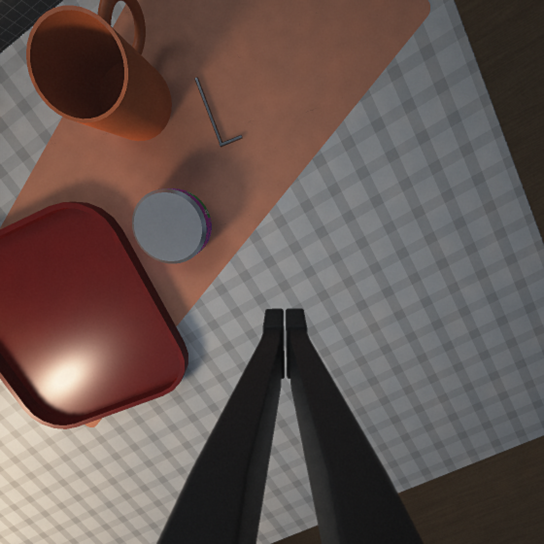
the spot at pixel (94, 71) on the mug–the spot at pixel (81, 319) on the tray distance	296 mm
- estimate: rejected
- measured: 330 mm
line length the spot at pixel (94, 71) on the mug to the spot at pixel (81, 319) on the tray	330 mm
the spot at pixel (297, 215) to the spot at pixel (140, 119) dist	213 mm
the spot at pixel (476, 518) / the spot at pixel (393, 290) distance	2123 mm
